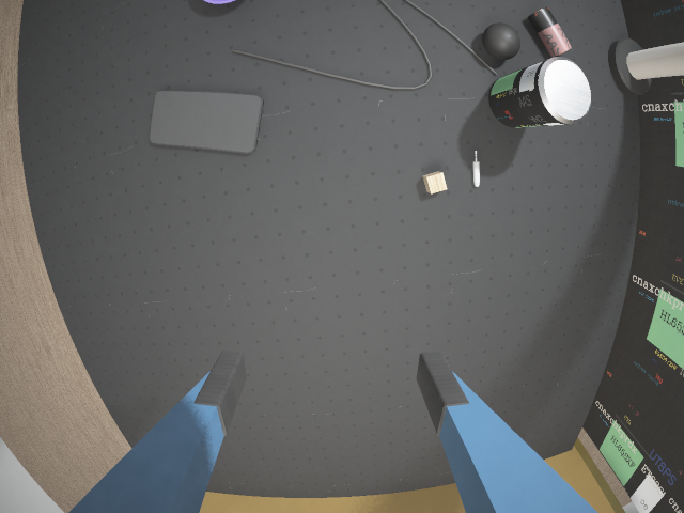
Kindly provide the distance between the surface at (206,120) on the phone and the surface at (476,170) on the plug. That's roughly 0.325 m.
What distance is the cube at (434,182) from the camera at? Somewhere near 0.357 m.
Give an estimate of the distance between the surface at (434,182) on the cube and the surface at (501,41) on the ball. I'd say 0.186 m.
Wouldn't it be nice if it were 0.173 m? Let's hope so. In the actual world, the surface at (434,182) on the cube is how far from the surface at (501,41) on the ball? Looks like 0.186 m.
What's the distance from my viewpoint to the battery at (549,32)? 0.285 m from the camera.
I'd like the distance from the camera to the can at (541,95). Depth: 0.234 m.
